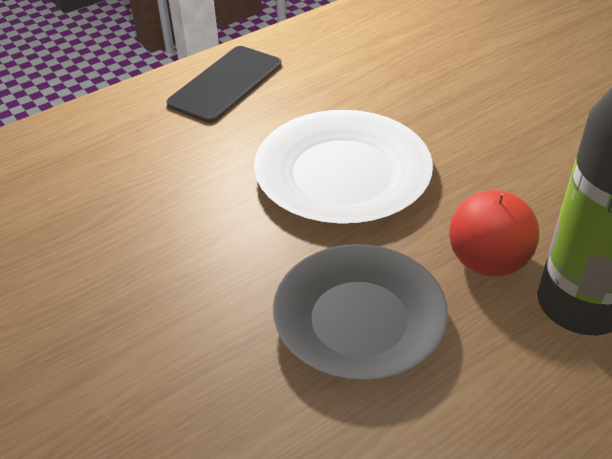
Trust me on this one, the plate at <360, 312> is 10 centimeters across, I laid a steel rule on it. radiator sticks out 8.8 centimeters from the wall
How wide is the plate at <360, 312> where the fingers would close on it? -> Using the given value, 10 centimeters.
